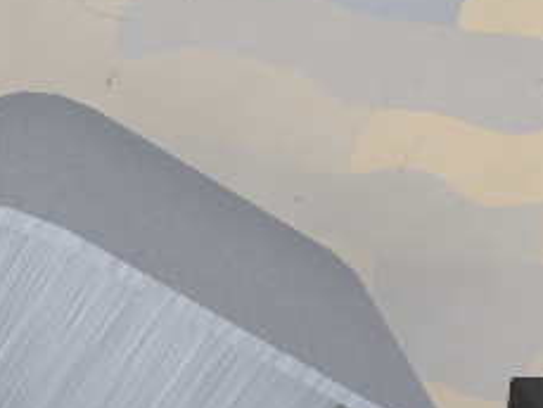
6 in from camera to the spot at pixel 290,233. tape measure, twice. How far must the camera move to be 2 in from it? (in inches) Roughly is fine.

Going by the figure you gave, it's 4 in.

